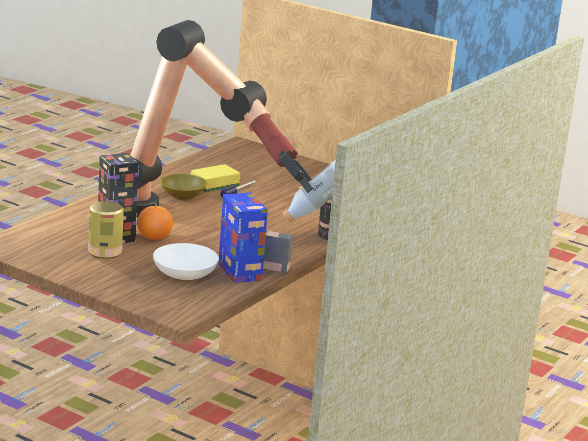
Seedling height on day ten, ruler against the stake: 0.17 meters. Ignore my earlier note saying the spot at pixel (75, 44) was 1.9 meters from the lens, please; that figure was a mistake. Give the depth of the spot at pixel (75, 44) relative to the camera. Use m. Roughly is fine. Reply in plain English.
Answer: It's 6.3 meters away.
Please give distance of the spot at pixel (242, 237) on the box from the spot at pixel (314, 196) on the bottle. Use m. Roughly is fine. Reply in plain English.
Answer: It comes to 0.2 meters.
